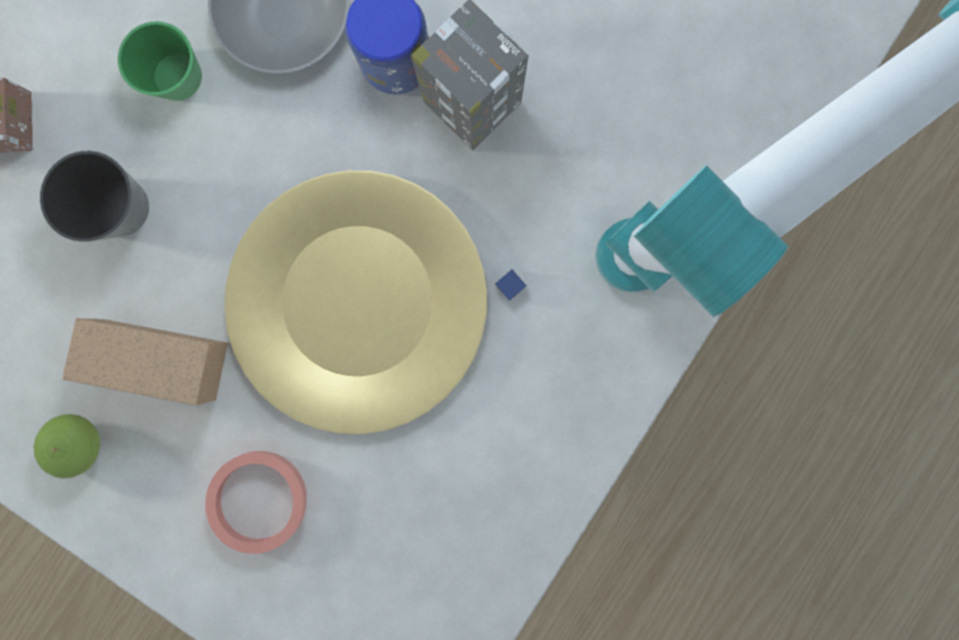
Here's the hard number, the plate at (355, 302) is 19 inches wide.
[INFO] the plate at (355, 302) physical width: 19 inches
